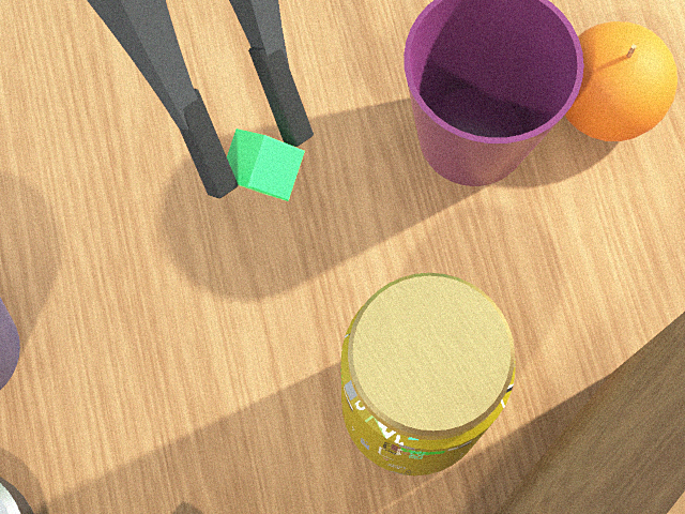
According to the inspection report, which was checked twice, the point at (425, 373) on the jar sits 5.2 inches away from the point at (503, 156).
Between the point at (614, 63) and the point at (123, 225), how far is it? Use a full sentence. The straight-line distance between the point at (123, 225) and the point at (614, 63) is 9.8 inches.
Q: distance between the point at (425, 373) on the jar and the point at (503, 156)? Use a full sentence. The direct distance between the point at (425, 373) on the jar and the point at (503, 156) works out to 5.2 inches.
